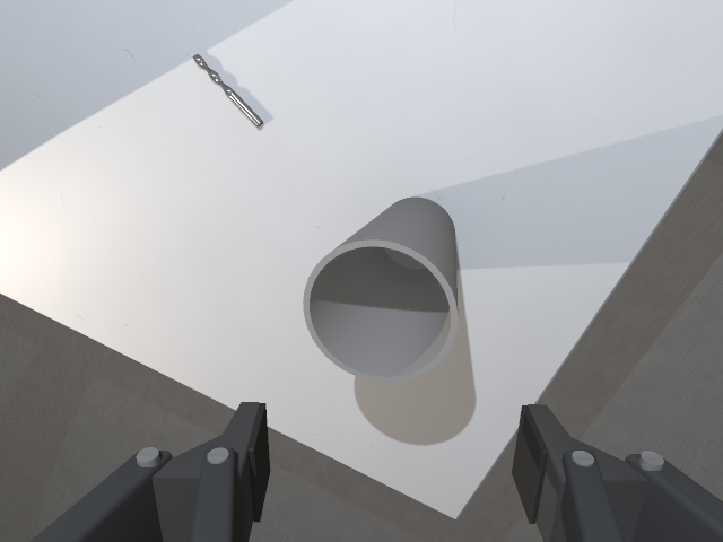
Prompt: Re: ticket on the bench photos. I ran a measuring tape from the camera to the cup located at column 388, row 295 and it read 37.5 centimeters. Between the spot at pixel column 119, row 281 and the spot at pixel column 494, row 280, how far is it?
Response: Straight line: 32.2 centimeters.

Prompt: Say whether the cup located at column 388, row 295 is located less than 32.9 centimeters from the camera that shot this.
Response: No

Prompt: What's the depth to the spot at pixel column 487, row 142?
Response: It's 37.2 centimeters away.

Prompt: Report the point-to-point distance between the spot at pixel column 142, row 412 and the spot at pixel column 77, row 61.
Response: 143.6 centimeters

